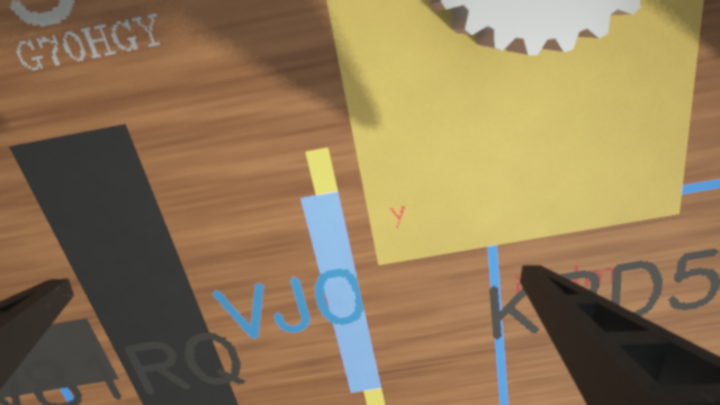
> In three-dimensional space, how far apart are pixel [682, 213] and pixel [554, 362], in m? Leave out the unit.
0.064
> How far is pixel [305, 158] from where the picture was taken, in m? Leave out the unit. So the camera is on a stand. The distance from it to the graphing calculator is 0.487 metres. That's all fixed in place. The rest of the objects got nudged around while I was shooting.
0.121
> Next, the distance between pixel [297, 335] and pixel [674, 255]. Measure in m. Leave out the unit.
0.123
